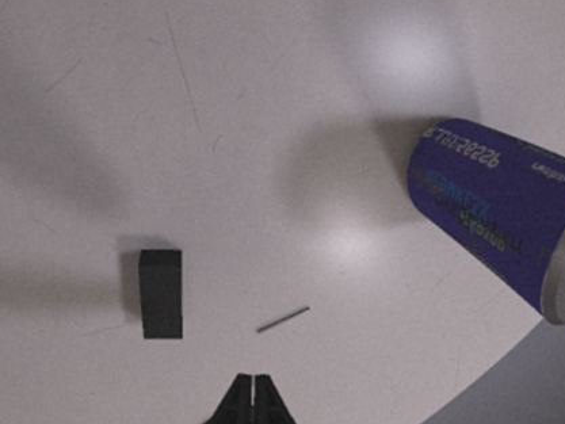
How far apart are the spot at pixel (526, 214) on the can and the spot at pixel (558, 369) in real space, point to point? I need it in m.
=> It's about 2.208 m.
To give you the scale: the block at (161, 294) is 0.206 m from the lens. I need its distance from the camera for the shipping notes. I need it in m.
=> It's 0.206 m, as stated.
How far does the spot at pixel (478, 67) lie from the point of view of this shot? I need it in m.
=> 0.216 m.
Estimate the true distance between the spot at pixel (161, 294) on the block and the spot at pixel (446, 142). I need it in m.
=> 0.171 m
